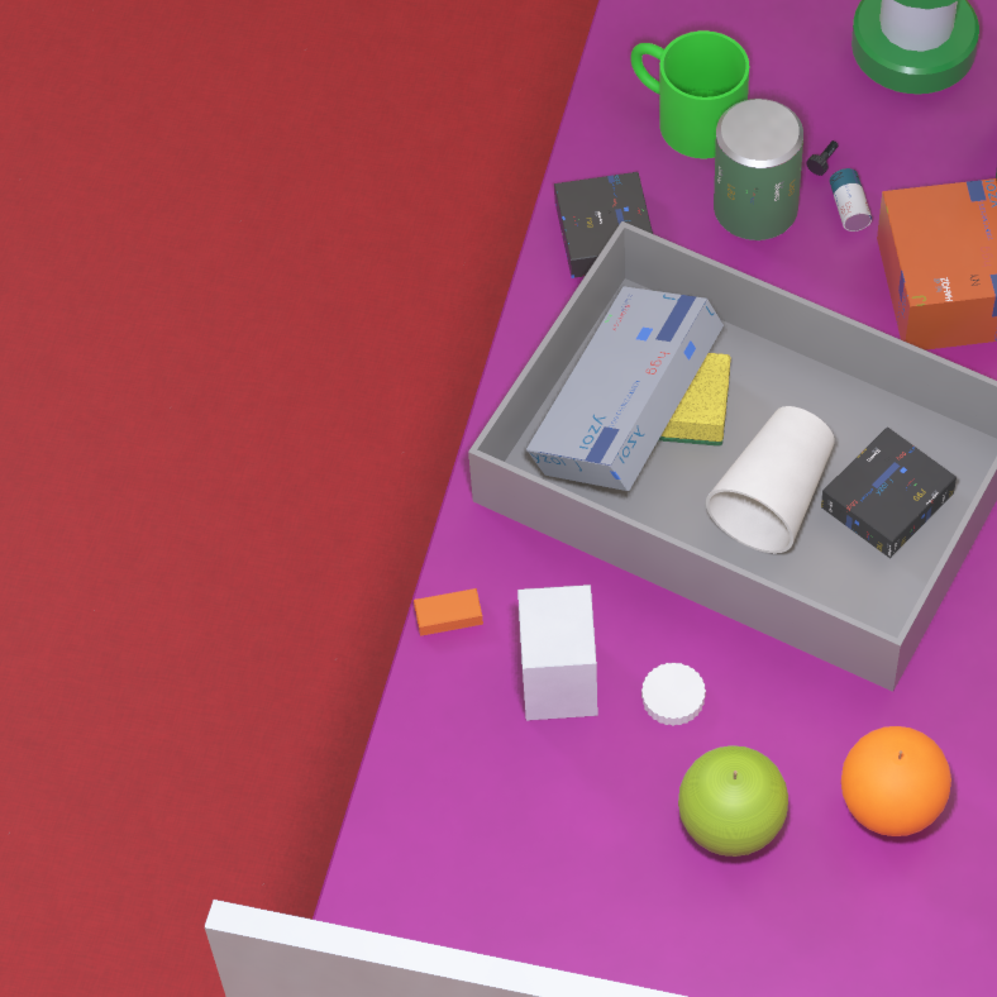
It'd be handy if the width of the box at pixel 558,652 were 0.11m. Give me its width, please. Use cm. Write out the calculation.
Distance from the camera ≈ 223.3 cm
Opposite edges: (521, 655), (594, 650)
Apparent span = sqrt((594 - 521)^2 + (655 - 650)^2) = 73 px
Focal length ≈ 2940 px
Actual span = distance from the camera * apparent span / focal length = 223.3 * 73 / 2940 = 5.5 cm
